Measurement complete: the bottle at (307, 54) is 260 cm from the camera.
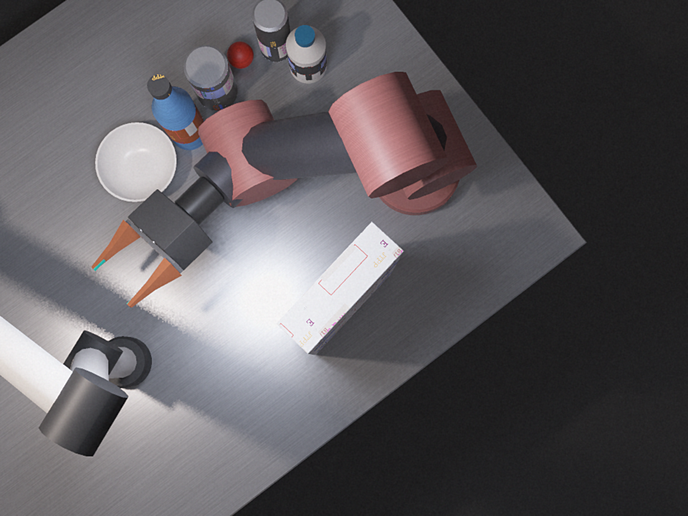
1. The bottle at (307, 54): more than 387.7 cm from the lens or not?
no
